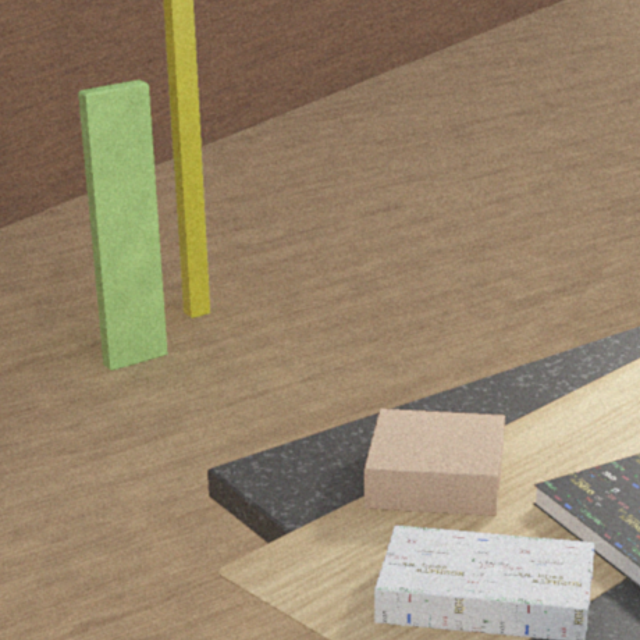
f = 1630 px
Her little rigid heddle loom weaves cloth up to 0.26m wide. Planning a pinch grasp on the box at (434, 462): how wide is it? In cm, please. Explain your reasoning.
Depth ≈ 123.9 cm
Opposite edges: (368, 458), (501, 466)
Size in the image = √((501 - 368)² + (466 - 458)²) = 133 px
Actual size = depth · size in the image / focal length = 123.9 · 133 / 1630 = 10.1 cm
